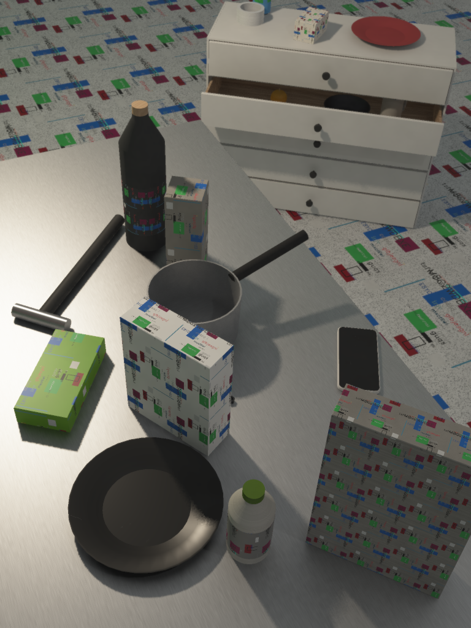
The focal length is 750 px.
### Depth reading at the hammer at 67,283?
~1447mm.

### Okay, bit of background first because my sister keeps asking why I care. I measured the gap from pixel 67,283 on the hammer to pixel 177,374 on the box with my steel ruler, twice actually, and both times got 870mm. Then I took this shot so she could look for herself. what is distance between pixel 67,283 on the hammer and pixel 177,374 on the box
870mm.

